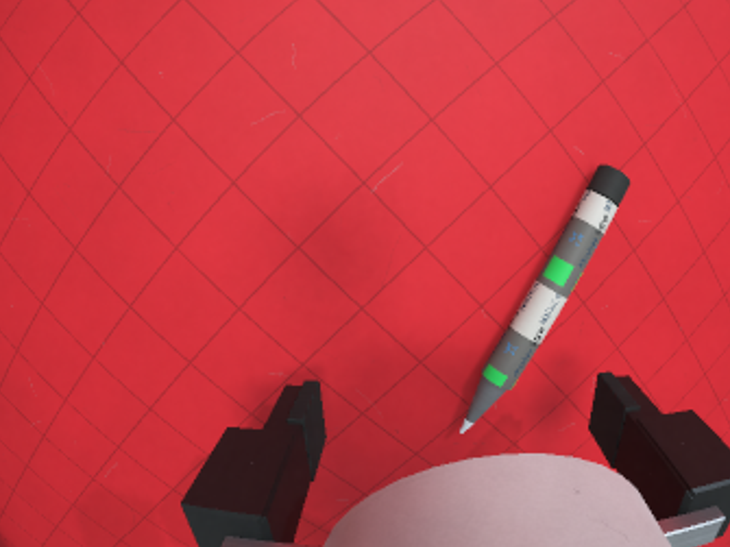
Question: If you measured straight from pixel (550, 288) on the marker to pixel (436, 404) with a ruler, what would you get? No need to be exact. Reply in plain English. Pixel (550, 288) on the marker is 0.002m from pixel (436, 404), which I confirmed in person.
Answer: I think there's been a mix-up: it looks like 0.07m, not 0.002m.

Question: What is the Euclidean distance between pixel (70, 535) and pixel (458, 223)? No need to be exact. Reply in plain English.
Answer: It comes to 0.29m.

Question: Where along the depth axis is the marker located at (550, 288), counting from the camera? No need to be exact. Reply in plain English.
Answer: The depth is 0.16m.

